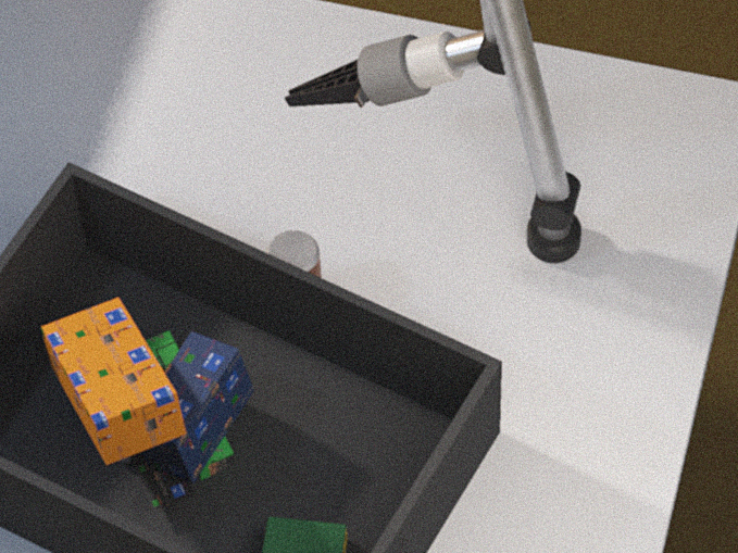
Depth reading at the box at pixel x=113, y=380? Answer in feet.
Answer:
11.3 feet.
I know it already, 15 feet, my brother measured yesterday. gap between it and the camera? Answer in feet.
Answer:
15 feet.
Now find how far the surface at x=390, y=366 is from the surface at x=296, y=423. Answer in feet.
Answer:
0.6 feet.
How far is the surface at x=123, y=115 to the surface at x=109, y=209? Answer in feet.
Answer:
1.1 feet.
